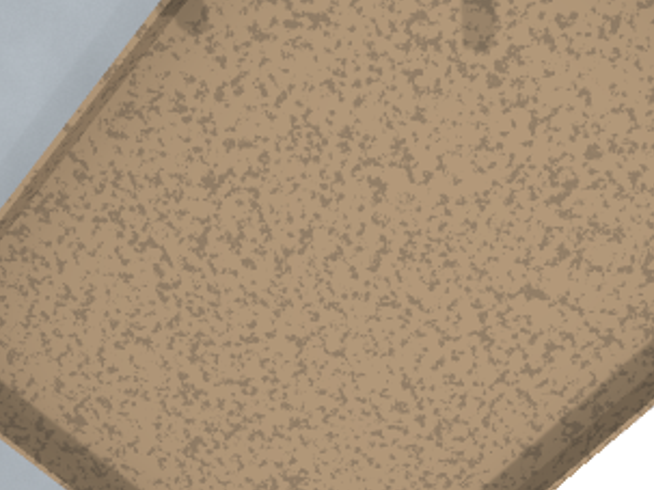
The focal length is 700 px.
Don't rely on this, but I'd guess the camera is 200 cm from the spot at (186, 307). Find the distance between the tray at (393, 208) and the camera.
22 cm

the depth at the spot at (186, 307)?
24.3 cm

